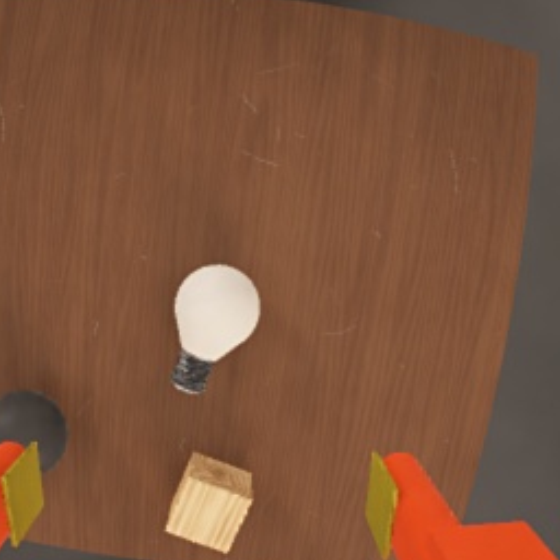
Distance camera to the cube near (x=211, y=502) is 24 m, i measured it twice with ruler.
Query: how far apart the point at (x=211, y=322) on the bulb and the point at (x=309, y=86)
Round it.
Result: 12cm
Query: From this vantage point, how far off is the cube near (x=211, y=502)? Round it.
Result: About 24cm, going by the photo. Is 24 m a typo?
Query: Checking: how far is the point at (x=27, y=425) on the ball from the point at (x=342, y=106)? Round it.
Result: 20cm
